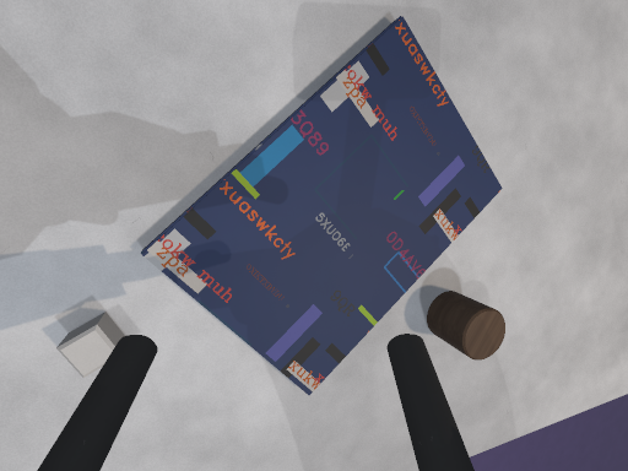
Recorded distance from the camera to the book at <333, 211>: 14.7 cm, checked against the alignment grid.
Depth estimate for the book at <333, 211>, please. 14.7 cm
